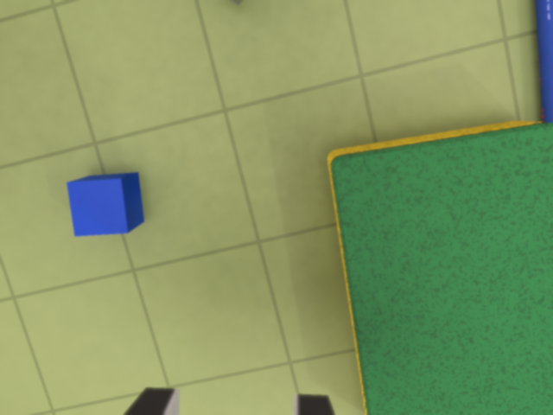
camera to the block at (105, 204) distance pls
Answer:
Roughly 6.3 inches from the viewpoint.
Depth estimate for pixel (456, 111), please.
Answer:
Its depth is about 6.6 inches.
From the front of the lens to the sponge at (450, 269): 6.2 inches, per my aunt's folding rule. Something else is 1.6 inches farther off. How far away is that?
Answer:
That would be 7.8 inches.
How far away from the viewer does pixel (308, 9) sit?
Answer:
The camera is 6.8 inches from pixel (308, 9).
